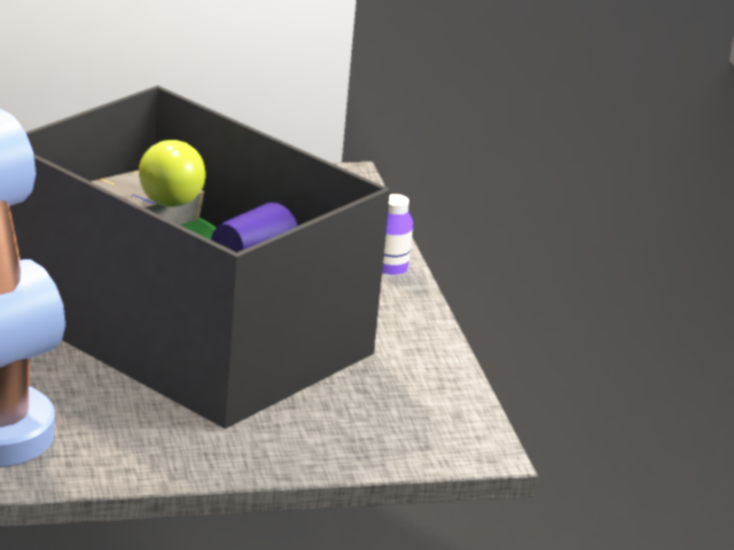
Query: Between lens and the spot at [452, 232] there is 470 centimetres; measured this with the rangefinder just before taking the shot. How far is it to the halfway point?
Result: 235 centimetres
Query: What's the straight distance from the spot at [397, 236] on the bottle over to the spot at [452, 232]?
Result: 161 centimetres
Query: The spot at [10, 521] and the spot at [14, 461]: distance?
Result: 8 centimetres
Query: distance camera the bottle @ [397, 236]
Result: 309 centimetres
